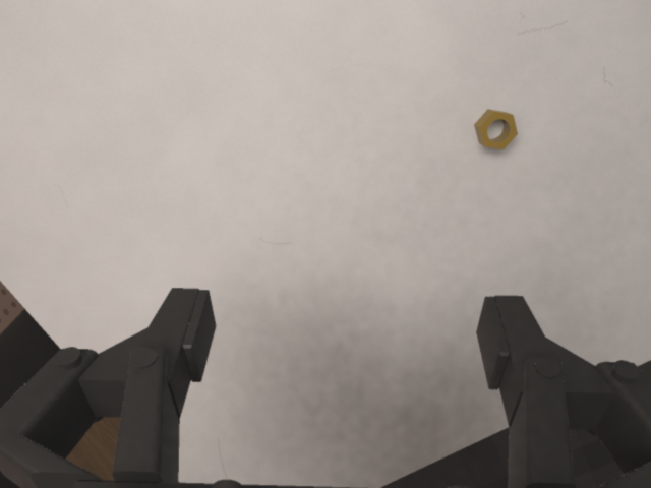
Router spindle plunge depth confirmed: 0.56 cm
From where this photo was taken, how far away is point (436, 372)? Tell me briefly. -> That's 24.2 cm.
